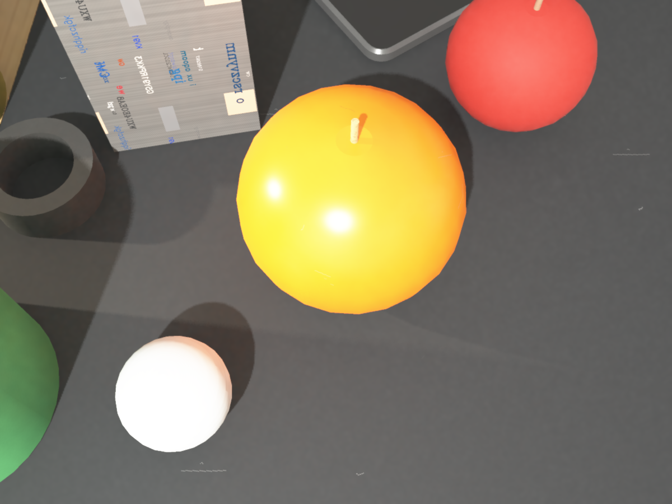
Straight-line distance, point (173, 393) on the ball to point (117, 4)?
13.3 centimetres
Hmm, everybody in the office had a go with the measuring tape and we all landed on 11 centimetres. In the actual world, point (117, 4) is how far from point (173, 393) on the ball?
11 centimetres
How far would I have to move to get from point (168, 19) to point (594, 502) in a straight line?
18.9 centimetres
